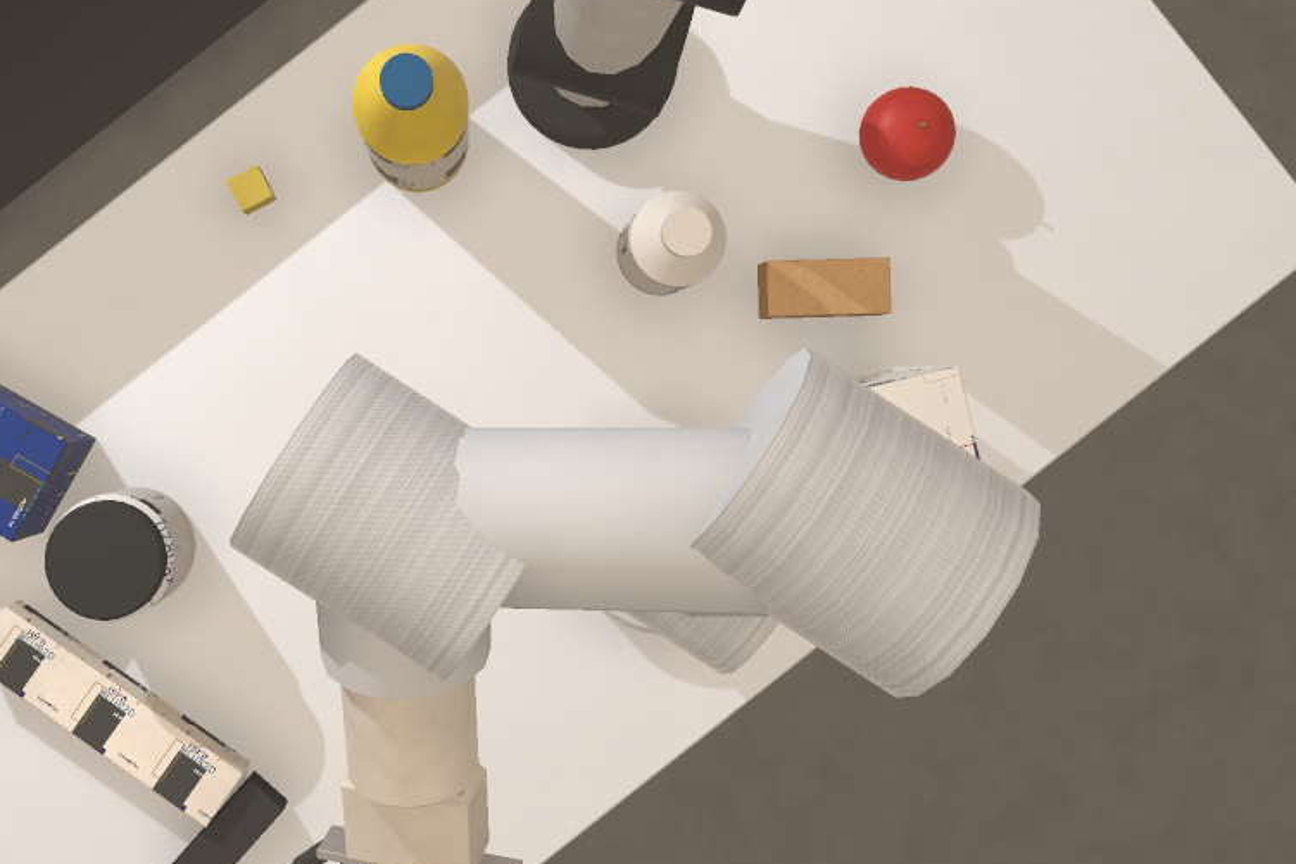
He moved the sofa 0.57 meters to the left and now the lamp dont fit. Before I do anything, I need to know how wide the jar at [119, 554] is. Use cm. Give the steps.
Depth ≈ 100.3 cm
Edge pixels: (47, 579), (191, 531)
Apparent span = sqrt((191 - 47)^2 + (579 - 531)^2) = 152 px
Focal length ≈ 1550 px
Real span = depth * apparent span / focal length = 100.3 * 152 / 1550 = 9.8 cm
